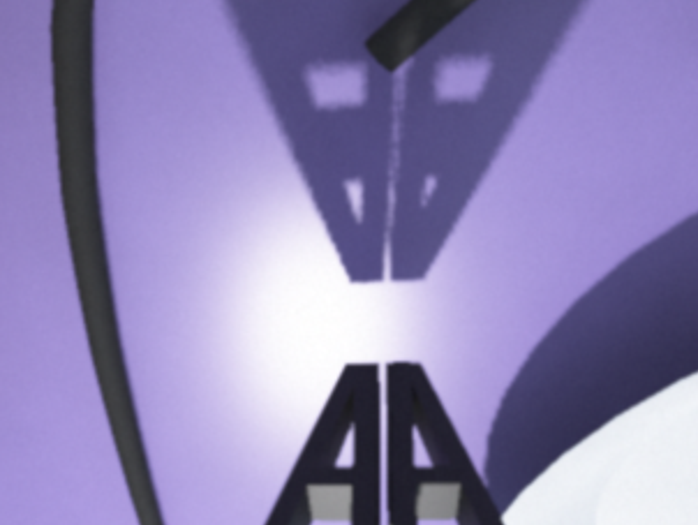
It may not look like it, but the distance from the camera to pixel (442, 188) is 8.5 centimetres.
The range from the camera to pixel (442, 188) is 8.5 centimetres.
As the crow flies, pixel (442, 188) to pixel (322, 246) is 1.6 centimetres.
